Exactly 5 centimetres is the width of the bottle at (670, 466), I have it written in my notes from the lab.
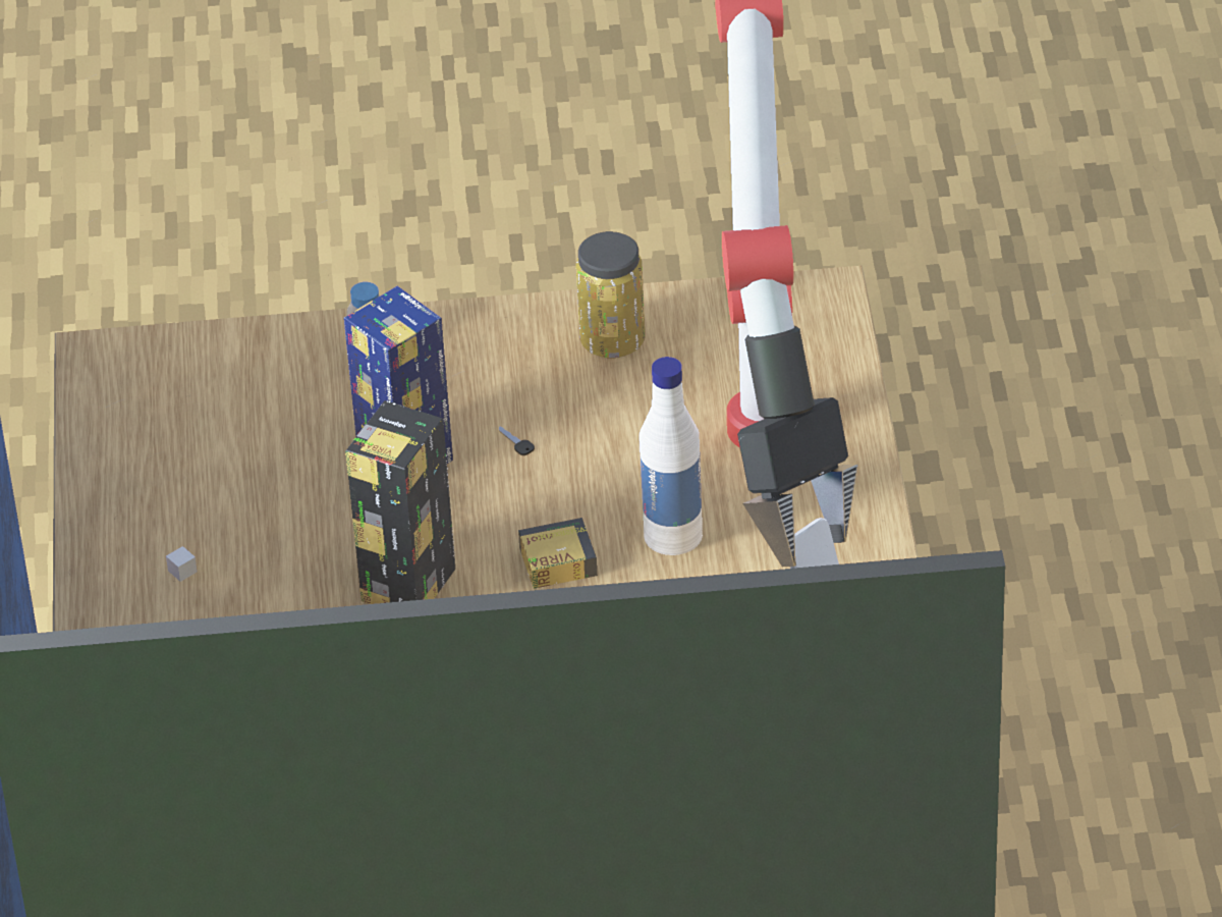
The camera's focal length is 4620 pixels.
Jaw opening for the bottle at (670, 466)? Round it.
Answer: 5 centimetres
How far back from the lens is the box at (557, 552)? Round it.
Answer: approximately 402 centimetres
